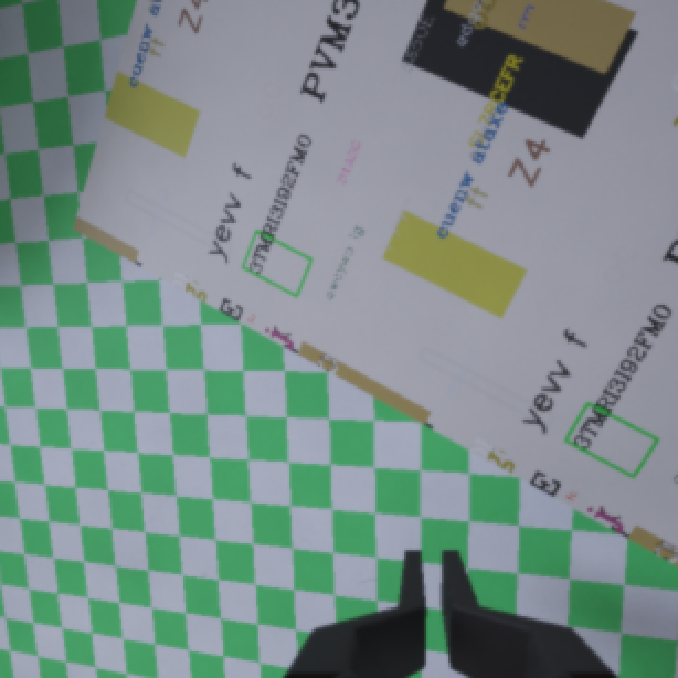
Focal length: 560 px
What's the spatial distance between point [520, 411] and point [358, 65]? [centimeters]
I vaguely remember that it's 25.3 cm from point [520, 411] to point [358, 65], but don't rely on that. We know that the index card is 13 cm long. 10.1
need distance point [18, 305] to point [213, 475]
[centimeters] 9.2
